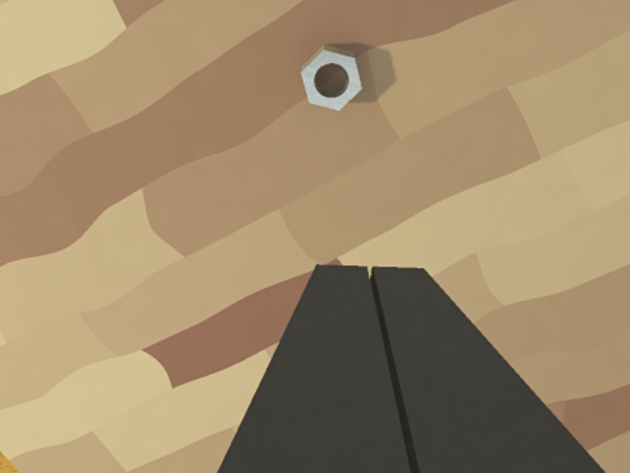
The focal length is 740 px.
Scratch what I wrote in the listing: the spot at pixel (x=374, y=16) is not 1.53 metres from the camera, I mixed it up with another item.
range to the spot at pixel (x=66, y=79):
0.23 metres
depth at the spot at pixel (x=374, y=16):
0.22 metres
